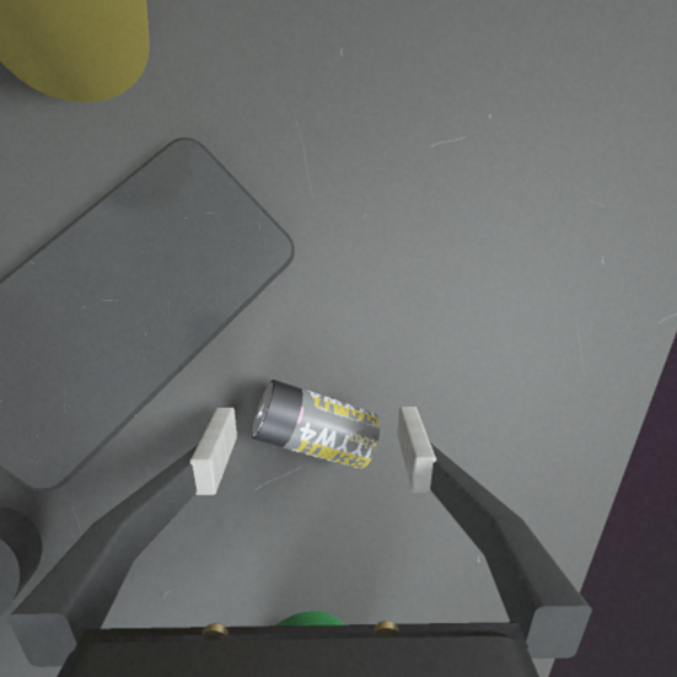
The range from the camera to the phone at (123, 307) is 0.151 m.
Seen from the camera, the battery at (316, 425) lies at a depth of 0.156 m.
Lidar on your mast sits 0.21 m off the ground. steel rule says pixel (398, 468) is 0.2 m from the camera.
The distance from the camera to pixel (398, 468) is 0.2 m.
